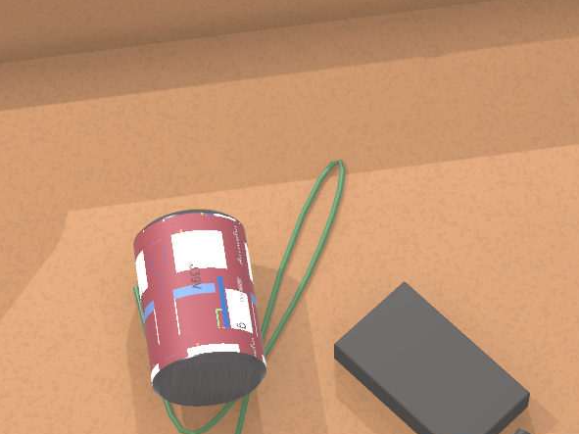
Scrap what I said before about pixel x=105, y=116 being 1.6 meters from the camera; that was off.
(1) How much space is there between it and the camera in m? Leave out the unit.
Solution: 1.91
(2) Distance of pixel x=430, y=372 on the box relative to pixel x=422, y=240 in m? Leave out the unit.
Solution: 0.11
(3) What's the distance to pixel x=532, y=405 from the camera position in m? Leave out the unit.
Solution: 1.8
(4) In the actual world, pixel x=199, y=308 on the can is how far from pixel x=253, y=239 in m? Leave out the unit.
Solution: 0.12
